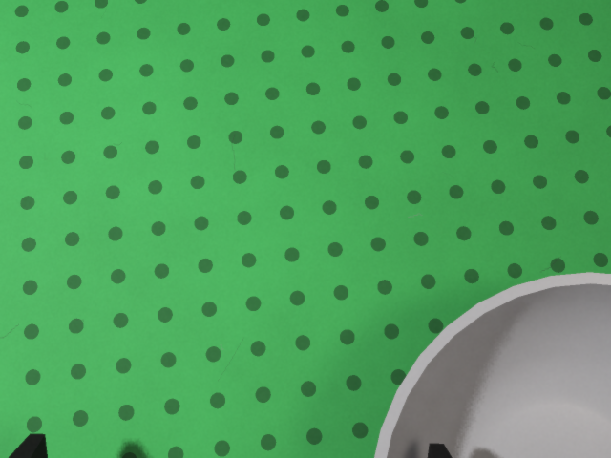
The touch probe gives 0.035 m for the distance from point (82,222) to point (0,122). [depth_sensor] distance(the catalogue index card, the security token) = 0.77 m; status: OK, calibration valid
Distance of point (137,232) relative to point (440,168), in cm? 7.7cm
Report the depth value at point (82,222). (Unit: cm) 14.5cm
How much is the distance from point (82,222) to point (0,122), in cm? 3.5cm
